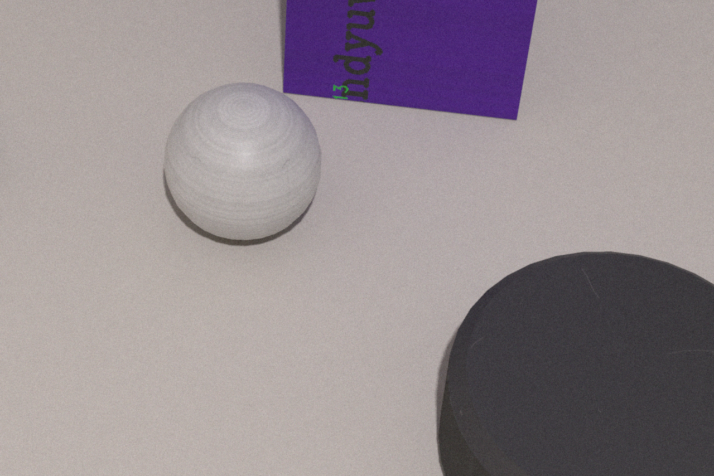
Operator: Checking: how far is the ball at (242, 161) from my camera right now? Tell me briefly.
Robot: About 51.3cm.
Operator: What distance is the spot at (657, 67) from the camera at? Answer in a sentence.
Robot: That's 59.7cm.
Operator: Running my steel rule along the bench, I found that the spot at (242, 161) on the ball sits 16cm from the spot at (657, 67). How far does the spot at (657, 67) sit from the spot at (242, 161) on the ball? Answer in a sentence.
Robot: It comes to 16cm.
